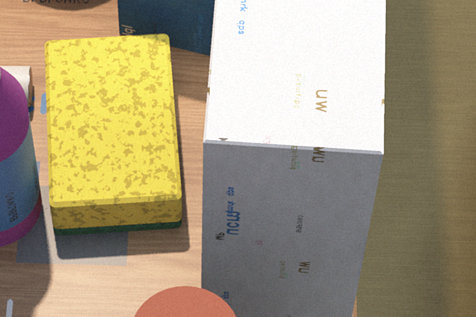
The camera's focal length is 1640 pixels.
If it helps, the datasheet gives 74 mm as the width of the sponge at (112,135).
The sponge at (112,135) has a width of 74 mm.
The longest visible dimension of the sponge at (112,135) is 118 mm.
